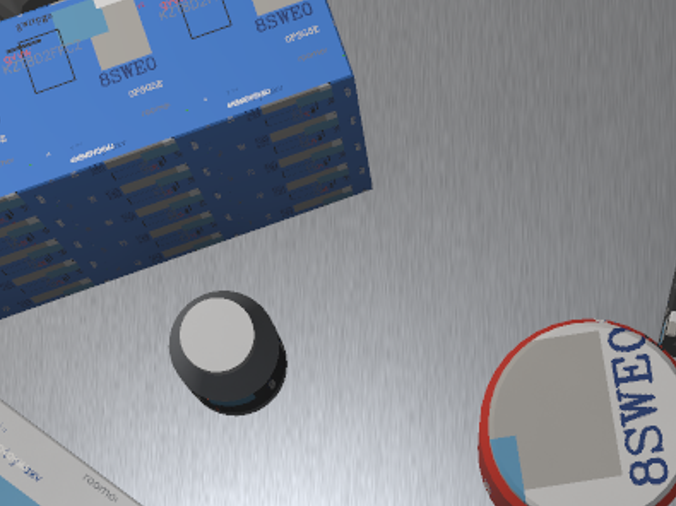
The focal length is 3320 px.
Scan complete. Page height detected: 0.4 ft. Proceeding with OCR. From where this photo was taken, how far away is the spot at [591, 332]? Its depth is about 4.3 ft.
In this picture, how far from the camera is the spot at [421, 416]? It's roughly 4.8 ft from the lens.
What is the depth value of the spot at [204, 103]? Depth: 3.9 ft.
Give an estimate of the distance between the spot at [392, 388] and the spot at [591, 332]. Roughly 0.5 ft.
